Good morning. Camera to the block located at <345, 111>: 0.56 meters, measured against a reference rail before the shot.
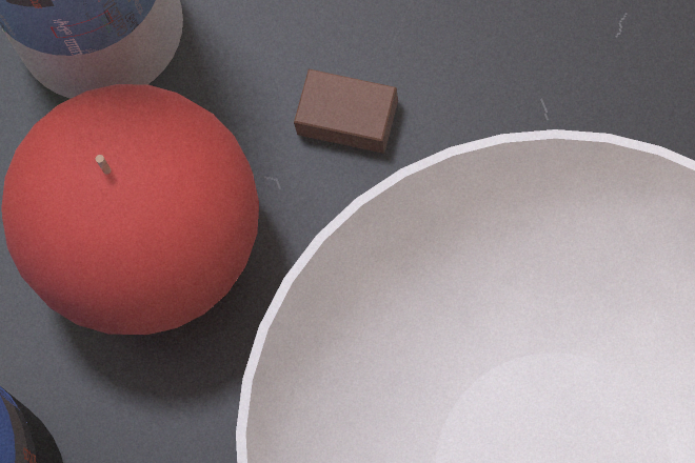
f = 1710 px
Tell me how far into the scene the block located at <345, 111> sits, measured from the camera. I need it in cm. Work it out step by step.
Distance = 56.0 cm, as given
Answer: 56.0 cm
